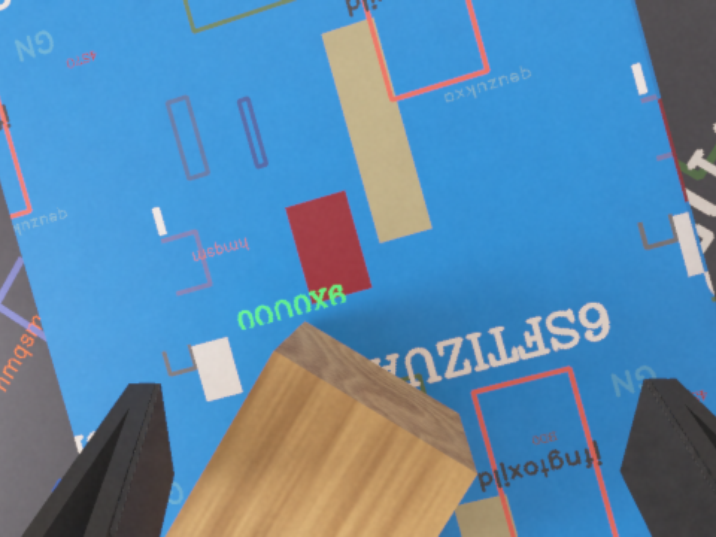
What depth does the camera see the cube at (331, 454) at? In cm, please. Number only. 10
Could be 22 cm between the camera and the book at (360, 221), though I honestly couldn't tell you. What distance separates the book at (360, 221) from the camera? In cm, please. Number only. 13
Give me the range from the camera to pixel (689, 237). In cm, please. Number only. 13
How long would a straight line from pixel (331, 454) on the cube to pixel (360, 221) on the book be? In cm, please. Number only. 5
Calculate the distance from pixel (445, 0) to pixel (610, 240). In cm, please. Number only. 5
